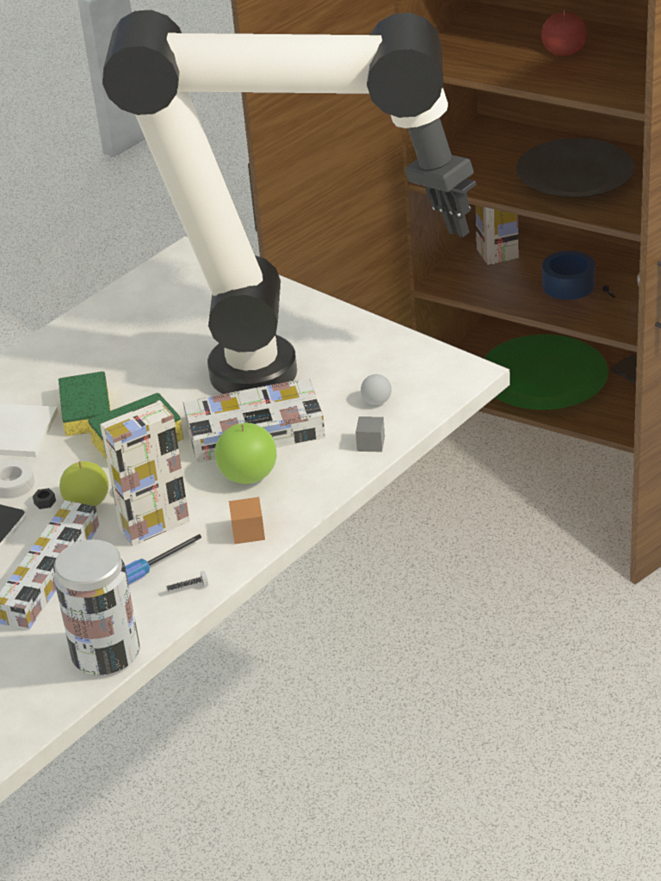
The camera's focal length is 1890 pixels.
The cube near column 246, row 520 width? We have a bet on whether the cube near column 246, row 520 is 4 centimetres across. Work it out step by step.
Distance from the camera ≈ 238.3 cm
Edge pixels: (232, 522), (262, 518)
Size in pixels = √((262 − 232)² + (522 − 518)²) = 30 px
Actual size = distance from the camera × size in pixels / focal length = 238.3 × 30 / 1890 = 3.8 cm
